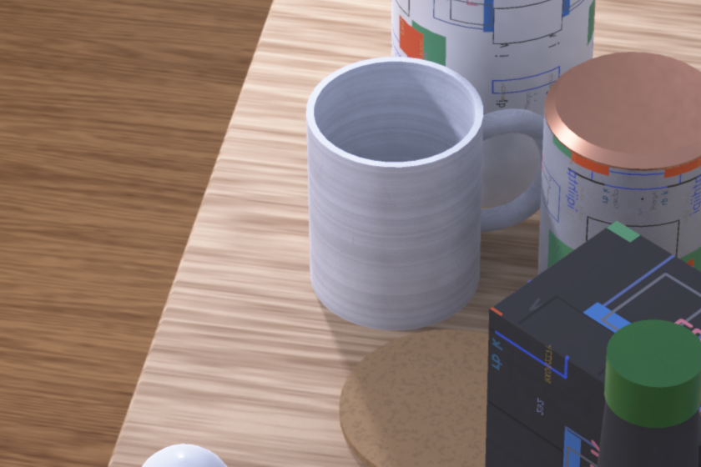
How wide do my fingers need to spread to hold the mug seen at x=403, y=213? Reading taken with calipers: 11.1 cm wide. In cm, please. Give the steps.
Real size = 11.1 cm (given)
No estimate is needed, so the answer is 11.1 cm.
